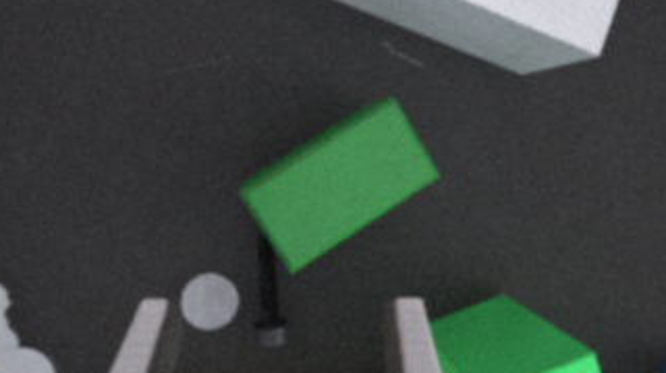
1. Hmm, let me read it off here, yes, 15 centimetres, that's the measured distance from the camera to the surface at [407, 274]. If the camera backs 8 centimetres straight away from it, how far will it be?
23 centimetres
